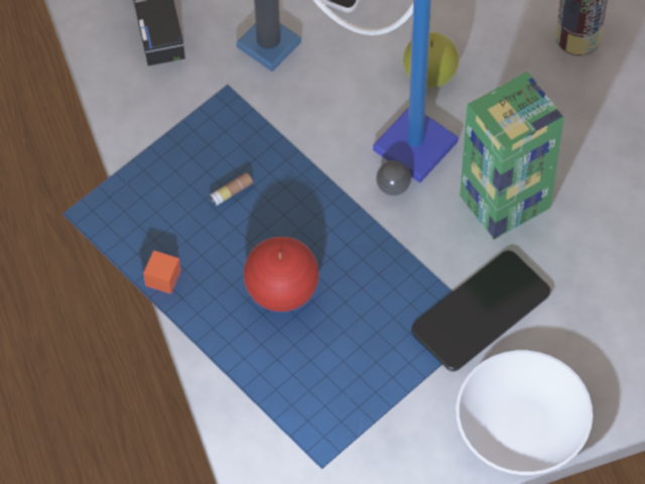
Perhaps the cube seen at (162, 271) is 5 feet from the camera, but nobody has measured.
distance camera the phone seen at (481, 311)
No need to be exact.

9 feet

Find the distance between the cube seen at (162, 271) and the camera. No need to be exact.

9 feet

